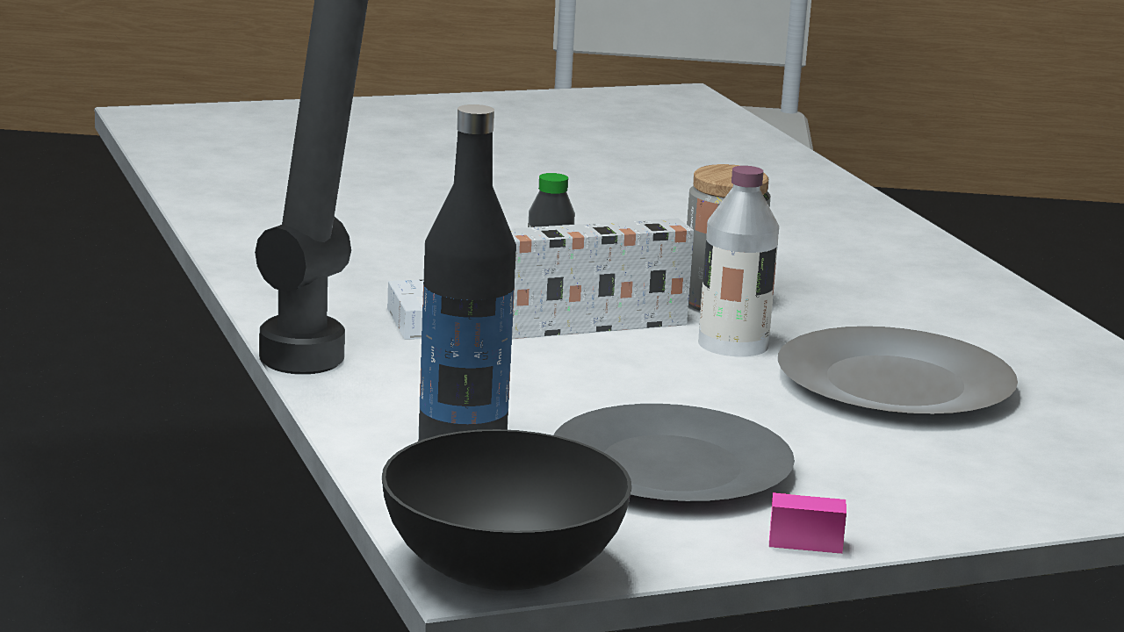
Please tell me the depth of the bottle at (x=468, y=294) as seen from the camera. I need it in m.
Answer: I'd estimate 1.83m.
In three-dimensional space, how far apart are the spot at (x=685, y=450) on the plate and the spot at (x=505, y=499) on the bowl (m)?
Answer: It's about 0.22m.
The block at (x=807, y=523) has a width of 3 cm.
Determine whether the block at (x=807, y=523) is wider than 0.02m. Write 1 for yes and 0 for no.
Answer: 1
